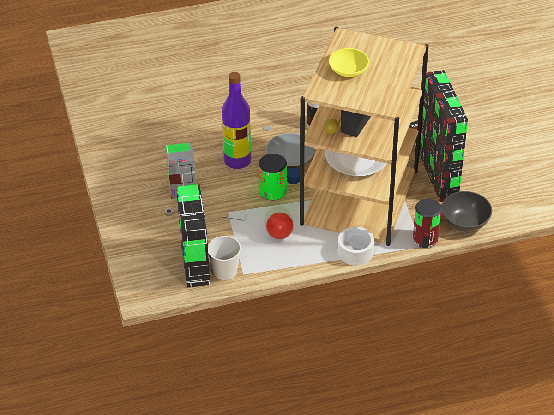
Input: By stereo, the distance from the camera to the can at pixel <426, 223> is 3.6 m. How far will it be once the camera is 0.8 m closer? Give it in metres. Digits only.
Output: 2.8
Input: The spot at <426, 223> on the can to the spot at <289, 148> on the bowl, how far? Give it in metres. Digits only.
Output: 0.52
